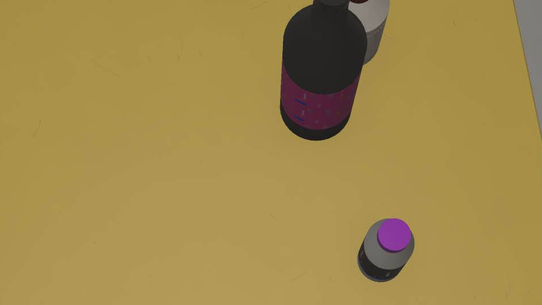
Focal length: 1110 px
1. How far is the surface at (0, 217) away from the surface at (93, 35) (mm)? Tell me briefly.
Just about 219 mm.
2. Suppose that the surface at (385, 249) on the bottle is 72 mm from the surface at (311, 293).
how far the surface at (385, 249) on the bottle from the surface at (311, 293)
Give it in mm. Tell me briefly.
That's given as 72 mm.
